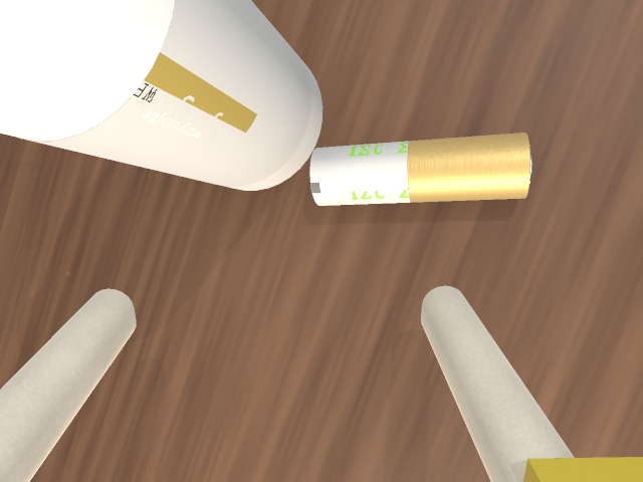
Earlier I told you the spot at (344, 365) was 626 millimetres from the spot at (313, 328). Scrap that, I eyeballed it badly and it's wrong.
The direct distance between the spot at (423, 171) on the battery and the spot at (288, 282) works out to 69 millimetres.
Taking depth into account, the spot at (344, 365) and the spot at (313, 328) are 18 millimetres apart.
